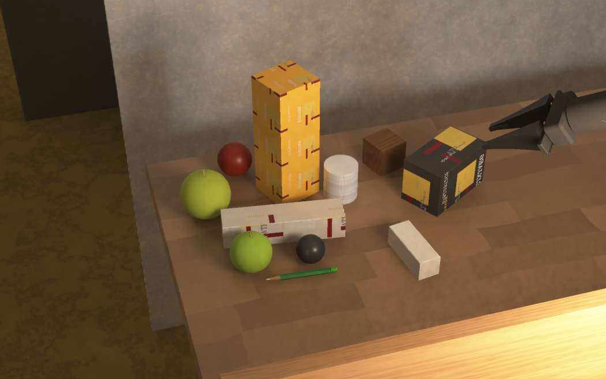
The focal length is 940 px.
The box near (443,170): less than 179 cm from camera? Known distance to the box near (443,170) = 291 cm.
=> No
